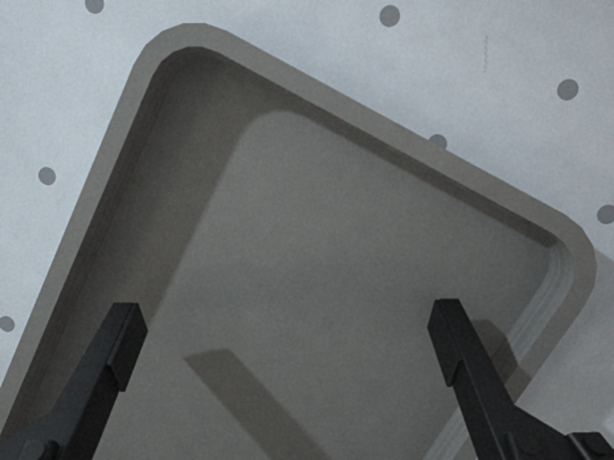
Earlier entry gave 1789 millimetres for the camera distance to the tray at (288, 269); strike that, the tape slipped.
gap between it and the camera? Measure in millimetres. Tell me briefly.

133 millimetres, roughly.

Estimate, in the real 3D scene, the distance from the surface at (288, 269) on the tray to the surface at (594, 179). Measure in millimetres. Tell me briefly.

Estimated: 101 millimetres.

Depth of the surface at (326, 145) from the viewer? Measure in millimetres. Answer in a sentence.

I'd say 125 millimetres.

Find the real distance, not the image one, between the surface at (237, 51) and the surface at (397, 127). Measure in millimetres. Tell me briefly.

About 49 millimetres apart.

